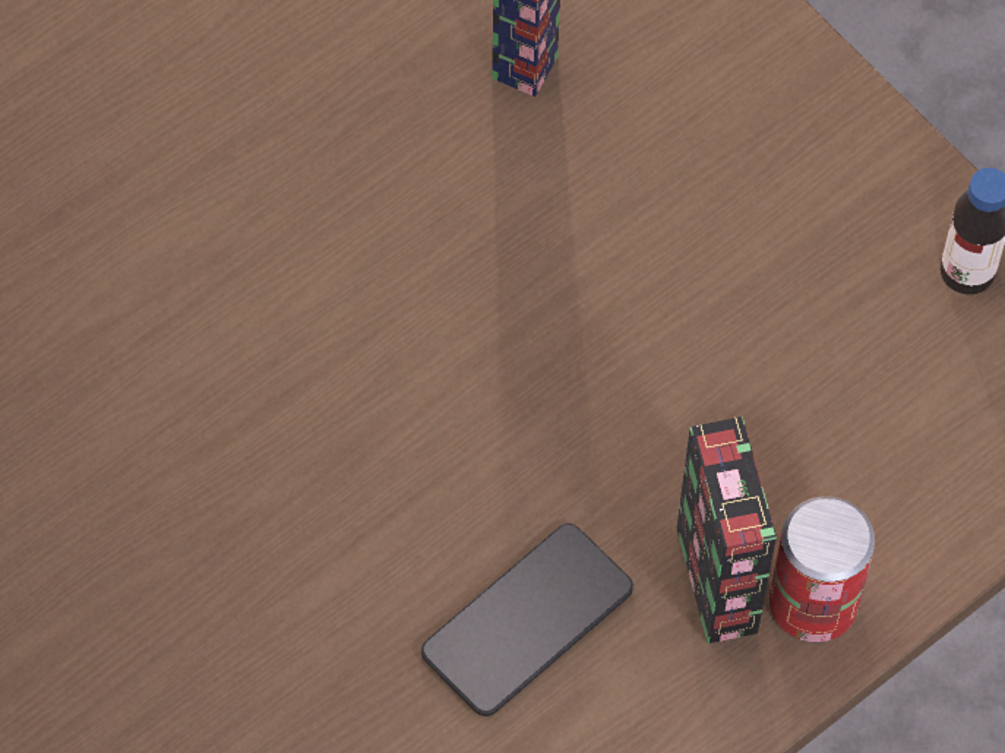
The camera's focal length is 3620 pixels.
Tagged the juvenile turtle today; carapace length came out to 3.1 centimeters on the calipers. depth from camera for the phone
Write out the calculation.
Actual size ≈ 7.4 cm
Edge pixels: (495, 582), (559, 656)
Size in the image = sqrt((559 - 495)^2 + (656 - 582)^2) = 98 px
Distance from the camera = focal length * actual size / size in the image = 3620 * 7.4 / 98 = 273.3 cm
